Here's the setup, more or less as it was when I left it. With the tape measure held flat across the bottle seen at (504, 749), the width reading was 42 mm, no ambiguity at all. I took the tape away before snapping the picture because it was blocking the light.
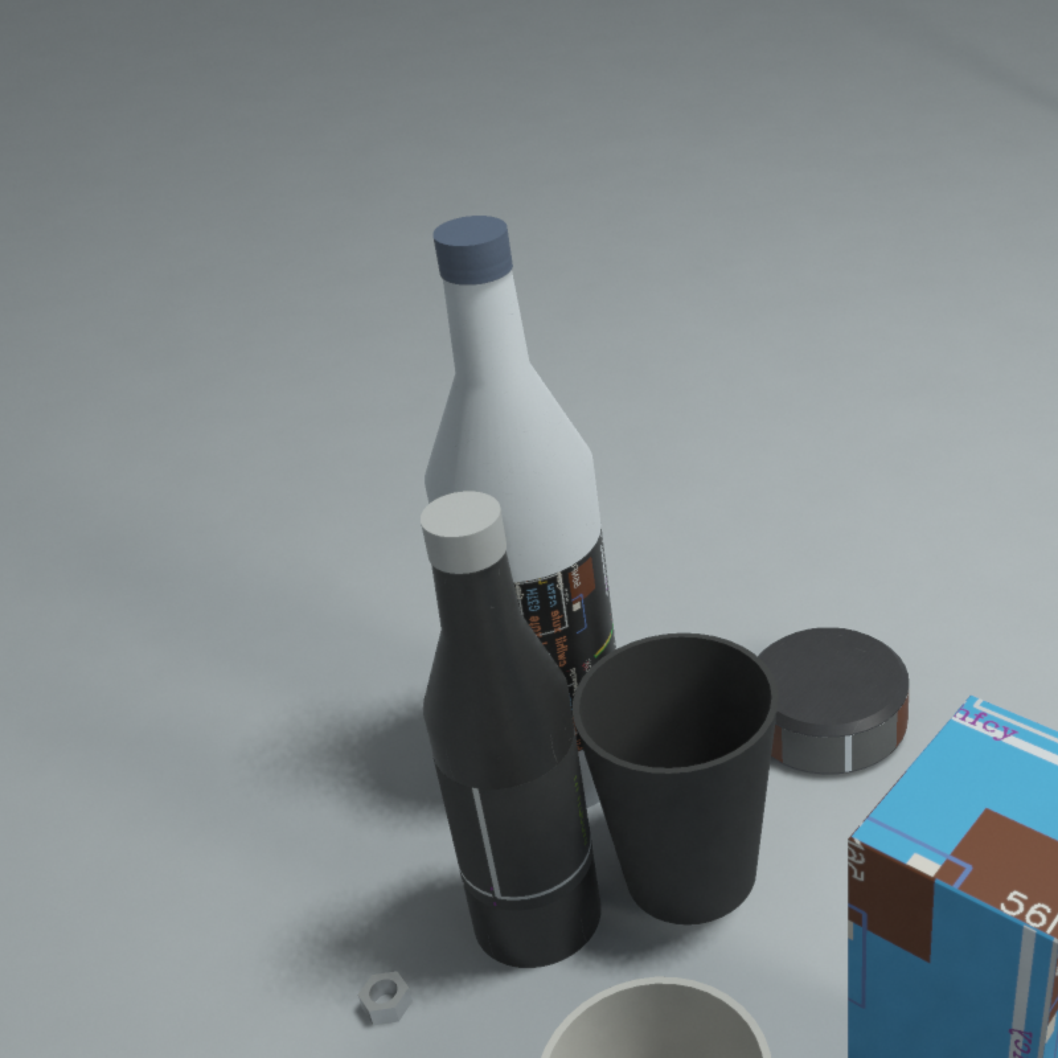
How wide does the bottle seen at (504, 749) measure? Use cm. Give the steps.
Actual size ≈ 4.2 cm, as given
Answer: 4.2 cm
